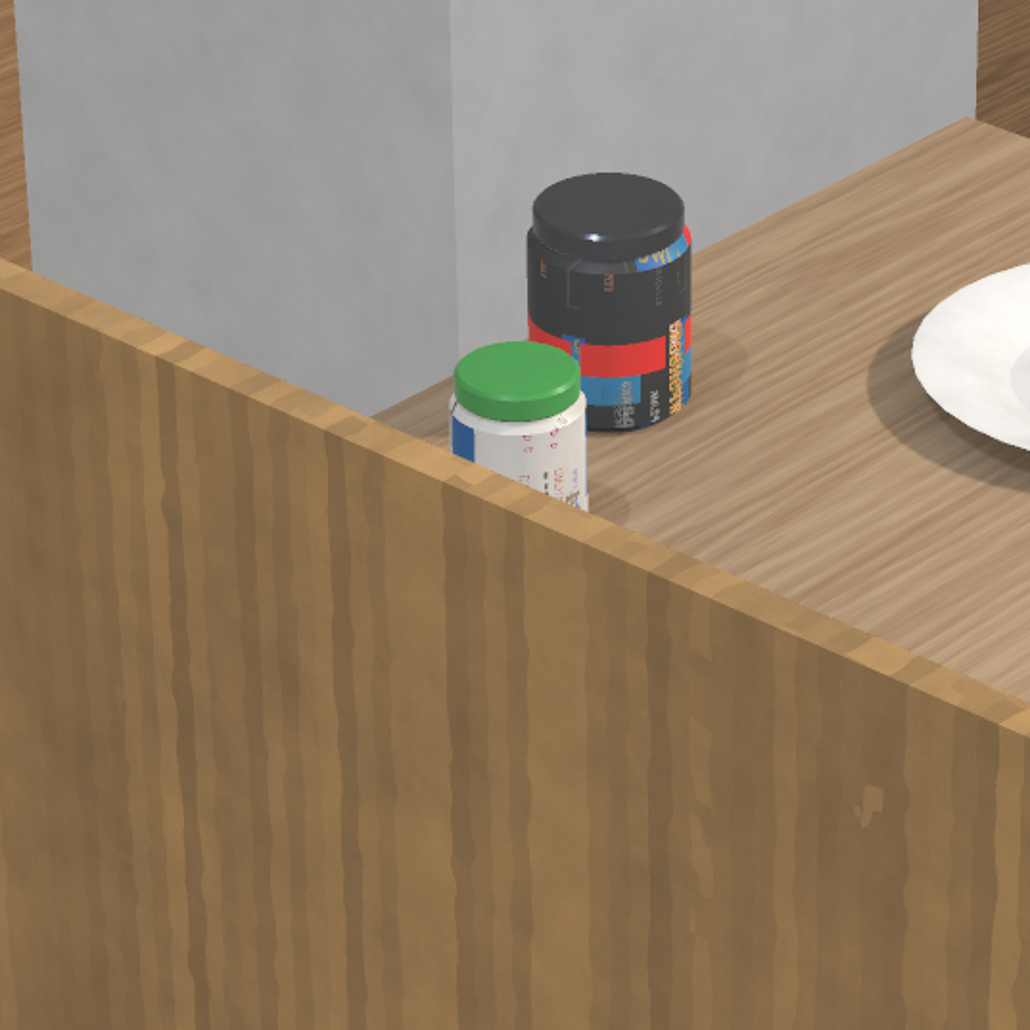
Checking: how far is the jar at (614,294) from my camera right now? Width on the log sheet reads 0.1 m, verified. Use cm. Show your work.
True size: about 10.0 cm, as given
Edge pixels: (527, 304), (688, 301)
Size in pixels = sqrt((688 - 527)^2 + (304 - 301)^2) = 161 px
Focal length: about 5520 px
Depth = focal length * true size / size in pixels = 5520 * 10.0 / 161 = 342.9 cm
